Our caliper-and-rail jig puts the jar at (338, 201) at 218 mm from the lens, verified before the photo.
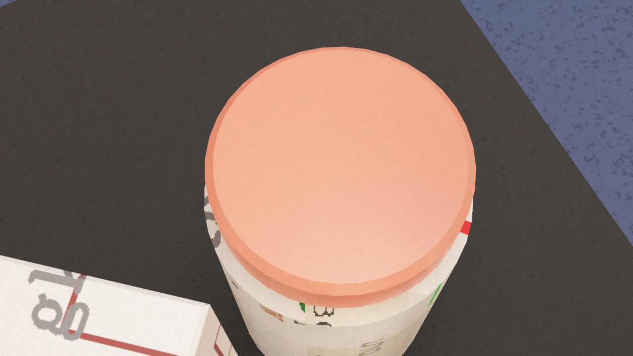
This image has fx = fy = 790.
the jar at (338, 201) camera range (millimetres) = 218
